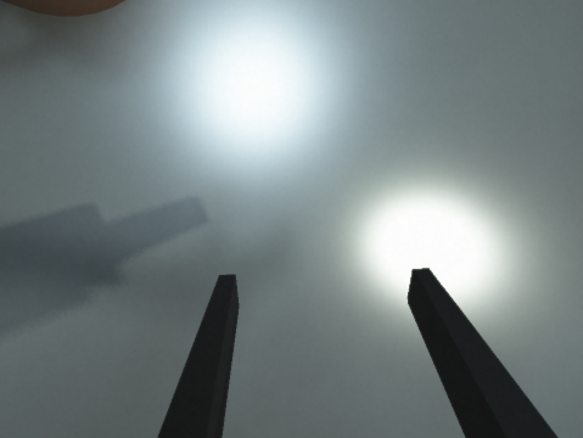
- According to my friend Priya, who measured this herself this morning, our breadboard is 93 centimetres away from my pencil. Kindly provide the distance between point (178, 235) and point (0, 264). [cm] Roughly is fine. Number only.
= 7
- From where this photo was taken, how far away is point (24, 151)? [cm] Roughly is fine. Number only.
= 16
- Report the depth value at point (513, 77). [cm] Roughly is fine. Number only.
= 20
